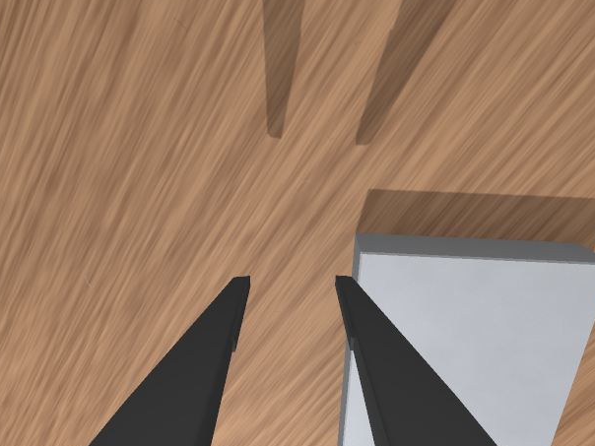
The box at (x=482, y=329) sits 16.5 cm from the camera.
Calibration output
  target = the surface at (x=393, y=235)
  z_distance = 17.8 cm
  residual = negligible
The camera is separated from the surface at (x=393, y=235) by 17.8 cm.
